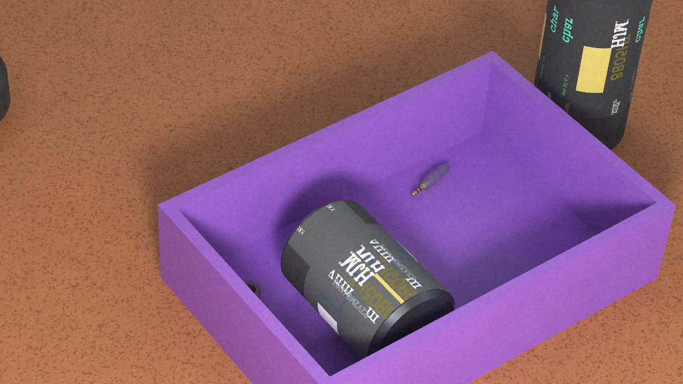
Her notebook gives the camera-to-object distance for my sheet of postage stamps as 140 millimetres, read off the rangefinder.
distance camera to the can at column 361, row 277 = 1165 millimetres.
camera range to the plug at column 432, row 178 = 1325 millimetres.
